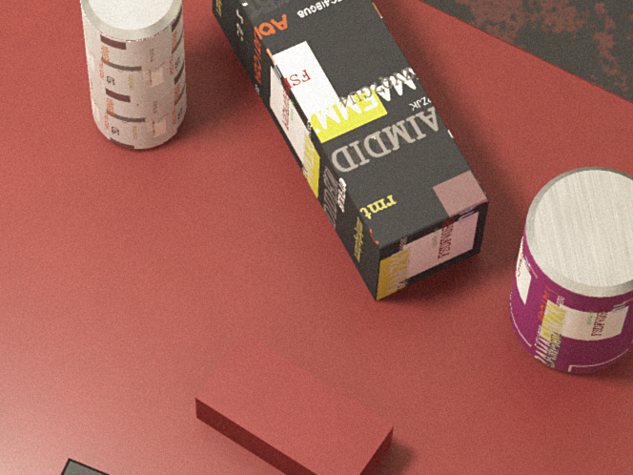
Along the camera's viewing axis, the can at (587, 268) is 1.45 metres out.
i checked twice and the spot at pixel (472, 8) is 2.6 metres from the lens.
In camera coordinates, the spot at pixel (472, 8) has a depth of 2.6 metres.
